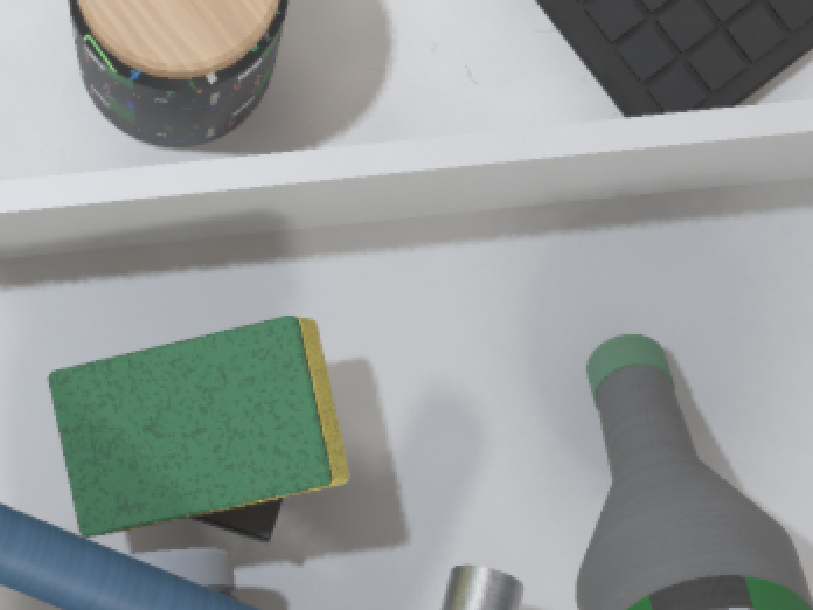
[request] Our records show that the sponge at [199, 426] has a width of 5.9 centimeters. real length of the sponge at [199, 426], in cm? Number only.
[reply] 9.5
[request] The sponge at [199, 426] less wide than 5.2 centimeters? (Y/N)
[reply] N.
